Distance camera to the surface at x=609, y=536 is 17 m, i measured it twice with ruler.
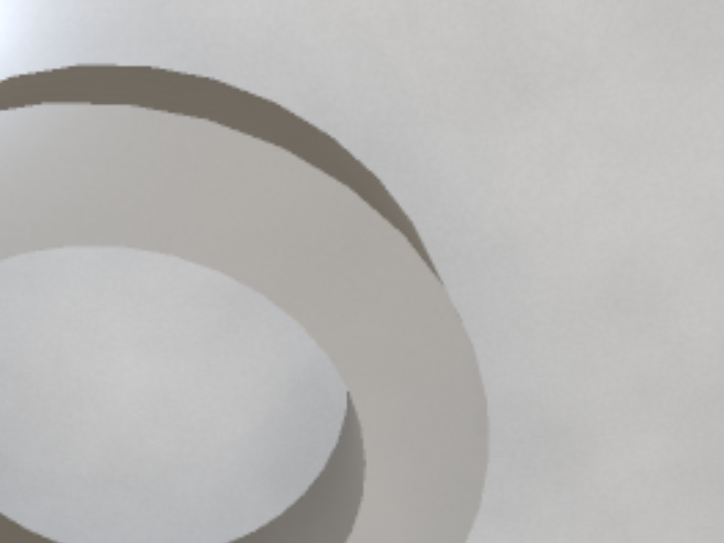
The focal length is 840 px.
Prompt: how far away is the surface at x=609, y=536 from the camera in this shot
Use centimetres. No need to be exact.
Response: It looks closer to 17 centimetres, so I'd double-check that 17 m.

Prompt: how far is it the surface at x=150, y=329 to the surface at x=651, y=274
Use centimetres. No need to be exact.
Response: Approx. 8 centimetres.

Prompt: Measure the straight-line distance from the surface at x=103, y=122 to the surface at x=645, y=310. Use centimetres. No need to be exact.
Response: Approx. 10 centimetres.

